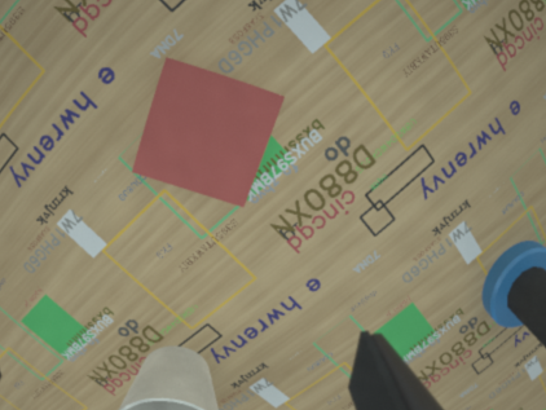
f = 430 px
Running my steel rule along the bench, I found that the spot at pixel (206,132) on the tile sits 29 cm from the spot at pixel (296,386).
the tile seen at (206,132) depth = 34 cm
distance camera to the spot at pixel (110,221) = 36 cm
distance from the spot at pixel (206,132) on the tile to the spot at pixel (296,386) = 29 cm
